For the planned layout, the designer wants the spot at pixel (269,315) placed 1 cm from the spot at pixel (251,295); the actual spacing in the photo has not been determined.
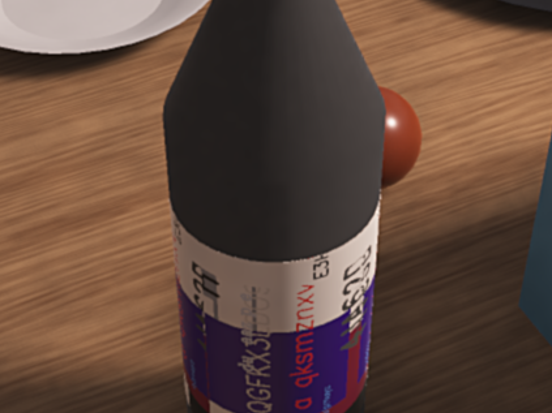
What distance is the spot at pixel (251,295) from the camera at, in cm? Estimated at 42 cm.
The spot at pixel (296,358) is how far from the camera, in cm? Its depth is about 44.3 cm.
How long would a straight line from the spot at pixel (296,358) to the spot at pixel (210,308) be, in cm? About 3.7 cm, straight-line.
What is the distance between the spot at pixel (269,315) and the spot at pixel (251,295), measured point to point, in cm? I'd say 1.2 cm.
